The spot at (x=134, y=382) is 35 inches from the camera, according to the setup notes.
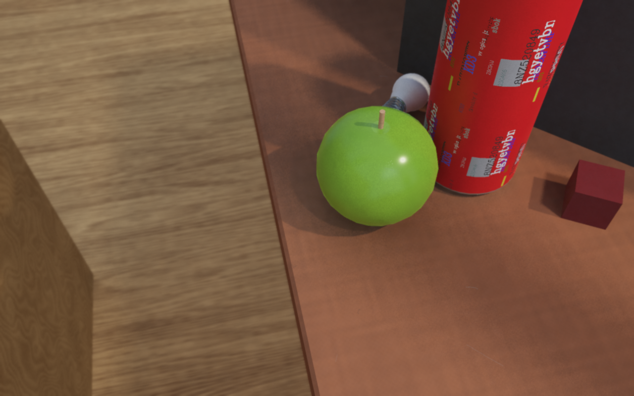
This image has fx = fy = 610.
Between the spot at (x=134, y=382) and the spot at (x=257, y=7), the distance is 27.2 inches.
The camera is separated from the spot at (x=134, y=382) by 35 inches.
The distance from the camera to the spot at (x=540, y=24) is 7.8 inches.
